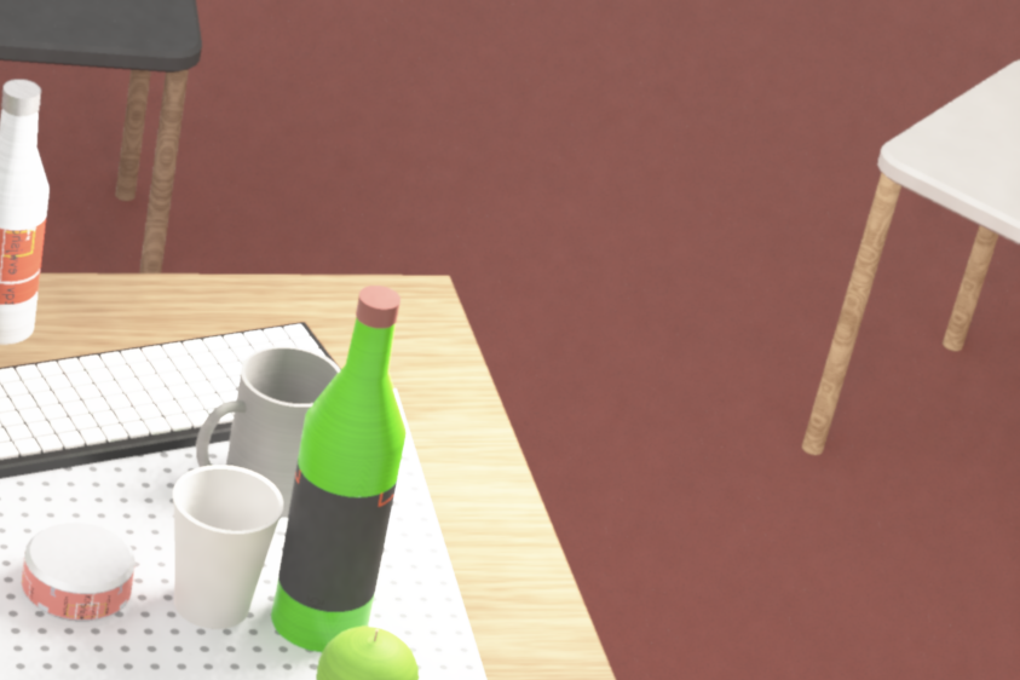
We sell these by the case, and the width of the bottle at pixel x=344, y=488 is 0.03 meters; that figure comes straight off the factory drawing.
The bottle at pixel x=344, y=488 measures 0.03 meters across.
